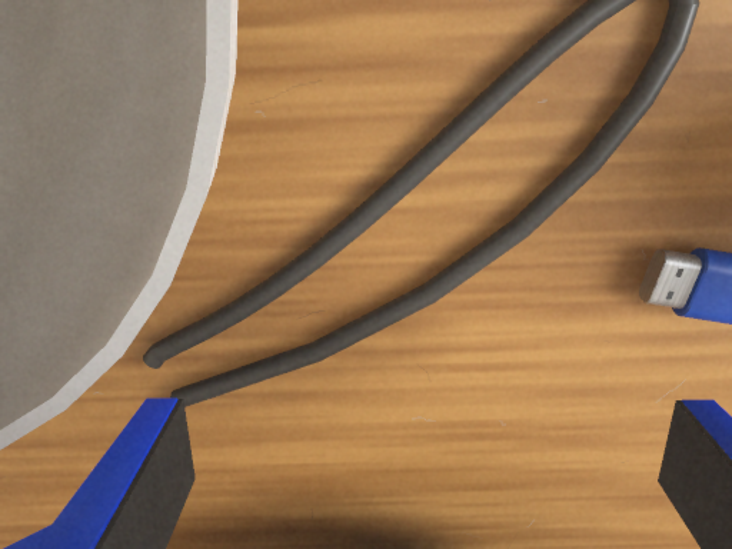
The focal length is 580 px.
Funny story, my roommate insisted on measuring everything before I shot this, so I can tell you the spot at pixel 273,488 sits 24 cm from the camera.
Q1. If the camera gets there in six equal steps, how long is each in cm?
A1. 4 cm

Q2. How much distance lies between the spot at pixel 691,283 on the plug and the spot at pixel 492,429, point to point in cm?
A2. 9 cm

